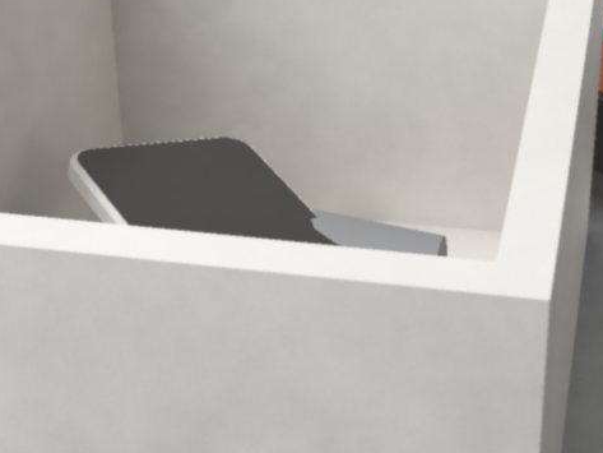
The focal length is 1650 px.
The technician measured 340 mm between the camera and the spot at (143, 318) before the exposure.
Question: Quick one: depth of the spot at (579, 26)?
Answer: 420 mm.

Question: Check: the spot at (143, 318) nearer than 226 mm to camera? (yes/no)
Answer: No.

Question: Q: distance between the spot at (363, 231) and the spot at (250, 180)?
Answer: It comes to 44 mm.

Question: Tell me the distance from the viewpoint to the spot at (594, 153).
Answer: Depth: 686 mm.

